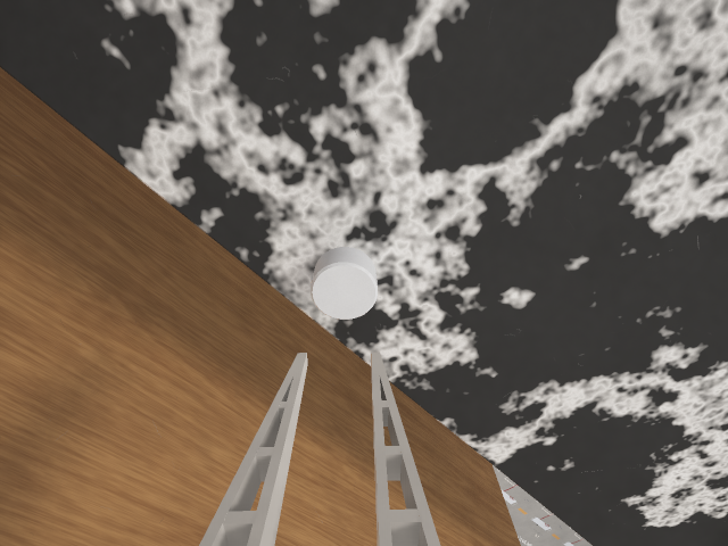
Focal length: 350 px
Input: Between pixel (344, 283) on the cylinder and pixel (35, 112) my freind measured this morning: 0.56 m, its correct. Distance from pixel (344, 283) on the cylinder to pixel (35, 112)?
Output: I'll go with the given 0.56 m.
